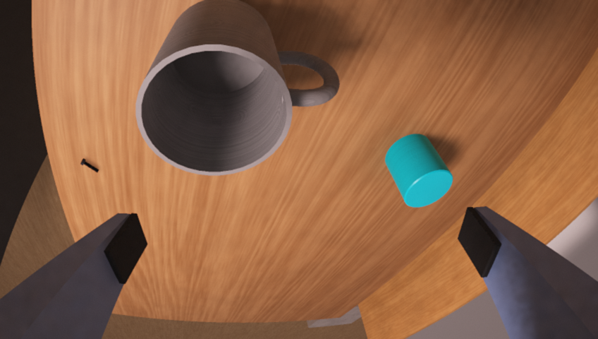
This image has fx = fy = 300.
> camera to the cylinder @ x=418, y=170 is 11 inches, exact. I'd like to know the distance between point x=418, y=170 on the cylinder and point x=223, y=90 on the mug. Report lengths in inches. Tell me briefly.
Straight line: 7.6 inches.
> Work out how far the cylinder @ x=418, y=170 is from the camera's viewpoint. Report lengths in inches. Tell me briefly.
Based on your figure, 11 inches.
